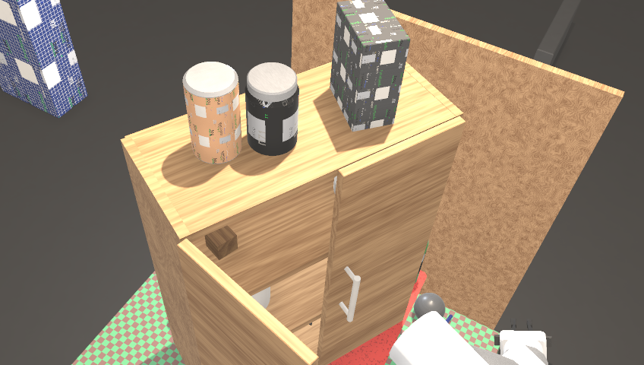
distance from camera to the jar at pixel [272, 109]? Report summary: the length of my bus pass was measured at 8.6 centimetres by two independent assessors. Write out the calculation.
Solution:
Real span ~ 12.1 cm
Opposite edges: (272, 62), (272, 155)
Apparent span = 155 - 62 = 93 px
Focal length ~ 620 px
Distance = focal length * real span / apparent span = 620 * 12.1 / 93 = 80.7 cm
